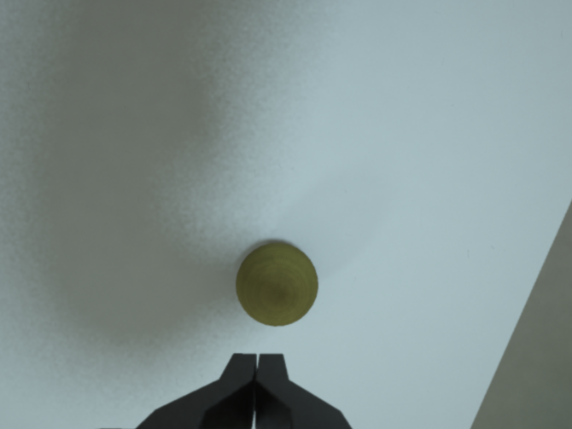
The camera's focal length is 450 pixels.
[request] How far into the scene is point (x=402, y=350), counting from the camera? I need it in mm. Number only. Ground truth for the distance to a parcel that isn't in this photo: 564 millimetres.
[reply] 407
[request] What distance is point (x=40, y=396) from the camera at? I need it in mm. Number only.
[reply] 409
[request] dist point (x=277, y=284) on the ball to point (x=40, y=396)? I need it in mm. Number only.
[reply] 254
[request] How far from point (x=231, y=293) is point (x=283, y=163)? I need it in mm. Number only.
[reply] 124
